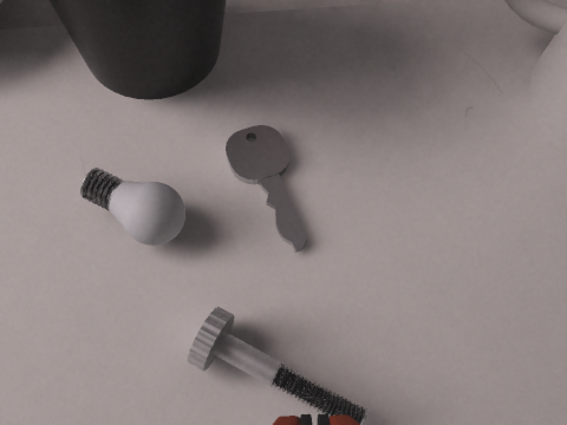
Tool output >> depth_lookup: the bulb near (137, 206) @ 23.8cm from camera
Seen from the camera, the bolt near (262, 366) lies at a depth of 22.2cm.
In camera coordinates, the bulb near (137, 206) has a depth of 23.8cm.
